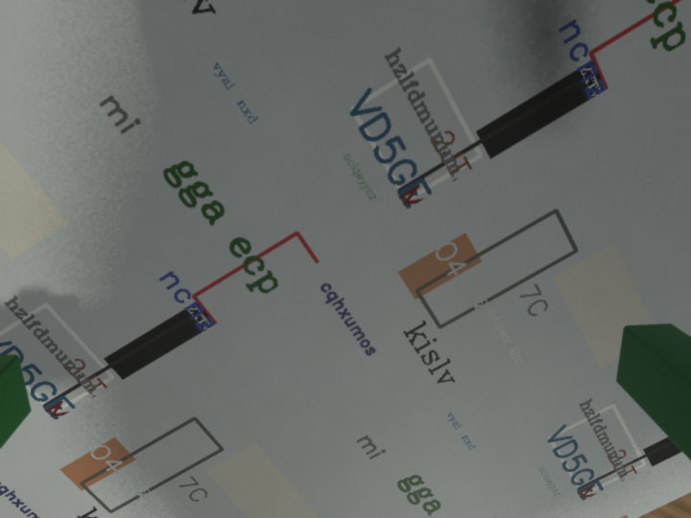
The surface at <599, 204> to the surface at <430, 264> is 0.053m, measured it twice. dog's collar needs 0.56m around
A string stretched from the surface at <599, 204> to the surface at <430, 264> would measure 0.053m.
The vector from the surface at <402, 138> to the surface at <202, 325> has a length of 0.083m.
